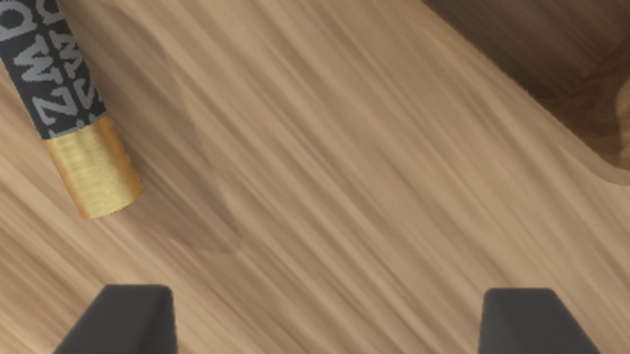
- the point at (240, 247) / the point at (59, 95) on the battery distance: 7.8 centimeters
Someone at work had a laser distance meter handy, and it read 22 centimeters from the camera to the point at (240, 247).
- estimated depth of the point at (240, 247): 22 centimeters
